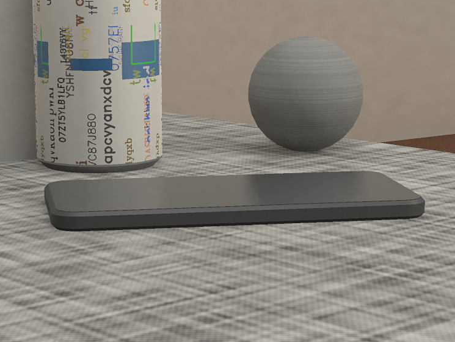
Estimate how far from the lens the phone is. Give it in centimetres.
Its depth is about 57.8 cm.
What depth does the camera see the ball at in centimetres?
Close to 72.3 cm.
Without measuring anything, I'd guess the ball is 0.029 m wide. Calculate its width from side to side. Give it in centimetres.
6.2 cm, roughly.
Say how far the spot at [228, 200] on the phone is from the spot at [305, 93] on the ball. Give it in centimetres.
Roughly 16.2 cm in a straight line.
